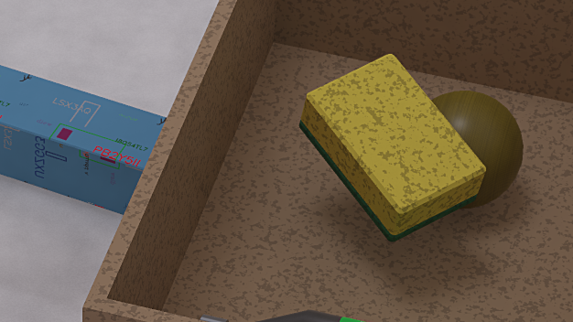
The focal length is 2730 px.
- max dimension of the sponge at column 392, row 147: 0.09 m
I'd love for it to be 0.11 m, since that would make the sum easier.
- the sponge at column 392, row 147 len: 0.09 m
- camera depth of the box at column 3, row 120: 1.56 m
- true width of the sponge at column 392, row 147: 0.06 m
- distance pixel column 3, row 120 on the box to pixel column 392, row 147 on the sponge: 0.22 m
